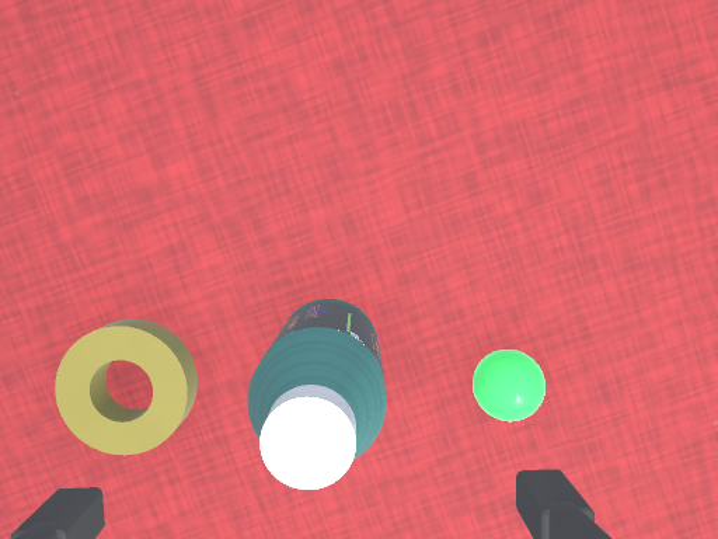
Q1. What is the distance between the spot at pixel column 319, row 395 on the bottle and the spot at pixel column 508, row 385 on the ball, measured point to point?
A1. Estimated: 128 mm.

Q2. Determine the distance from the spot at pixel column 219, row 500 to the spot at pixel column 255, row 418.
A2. 134 mm or so.

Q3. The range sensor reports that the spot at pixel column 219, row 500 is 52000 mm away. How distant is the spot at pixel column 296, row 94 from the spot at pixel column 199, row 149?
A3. Around 57 mm, point to point.

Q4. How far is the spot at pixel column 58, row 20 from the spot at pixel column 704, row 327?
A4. Roughly 370 mm in a straight line.

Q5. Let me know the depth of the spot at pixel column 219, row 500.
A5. I think there's been a mix-up: it looks like 324 mm, not 52000 mm.

